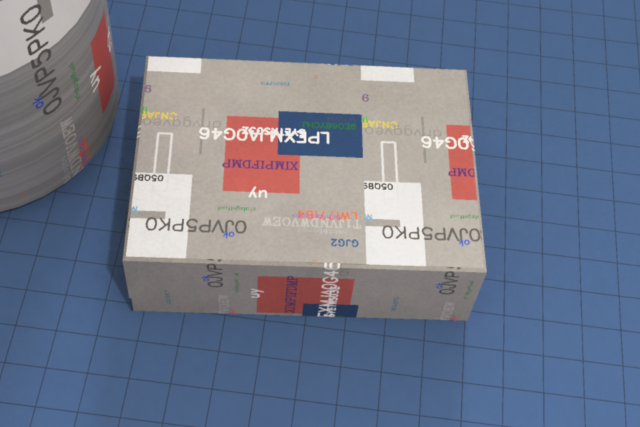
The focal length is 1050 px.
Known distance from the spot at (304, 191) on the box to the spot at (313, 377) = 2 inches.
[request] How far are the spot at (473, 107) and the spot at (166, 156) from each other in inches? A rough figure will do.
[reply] 4 inches
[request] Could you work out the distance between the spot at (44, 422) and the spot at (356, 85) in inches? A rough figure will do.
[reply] 5 inches
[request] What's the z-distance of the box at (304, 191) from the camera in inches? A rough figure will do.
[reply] 11 inches
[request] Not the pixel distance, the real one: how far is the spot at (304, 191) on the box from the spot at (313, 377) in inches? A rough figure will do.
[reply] 2 inches
